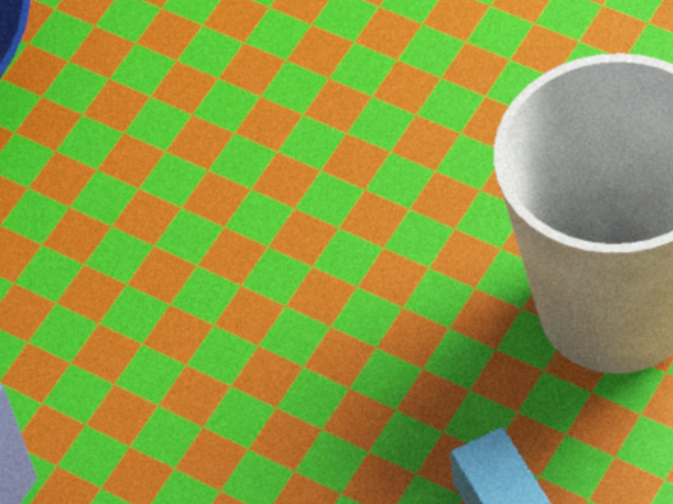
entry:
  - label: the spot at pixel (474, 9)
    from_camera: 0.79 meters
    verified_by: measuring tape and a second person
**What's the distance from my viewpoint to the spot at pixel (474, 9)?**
0.79 meters.

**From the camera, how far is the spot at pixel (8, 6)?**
0.79 meters.

